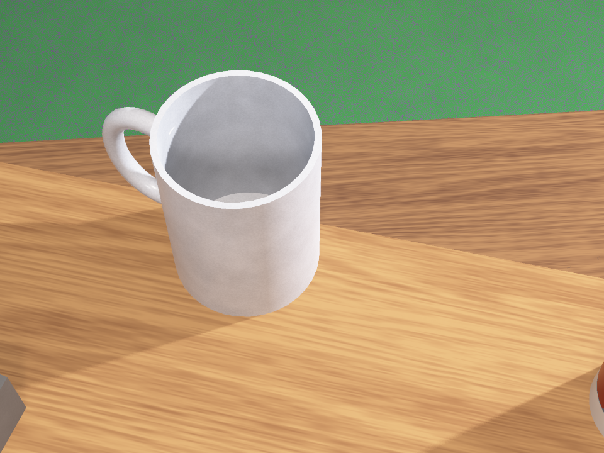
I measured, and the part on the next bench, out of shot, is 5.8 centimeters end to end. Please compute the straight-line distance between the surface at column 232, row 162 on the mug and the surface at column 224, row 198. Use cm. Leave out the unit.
2.8
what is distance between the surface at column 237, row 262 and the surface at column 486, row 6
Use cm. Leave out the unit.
129.8
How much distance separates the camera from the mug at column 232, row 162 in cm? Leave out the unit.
50
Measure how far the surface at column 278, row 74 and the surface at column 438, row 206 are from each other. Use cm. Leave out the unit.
107.8
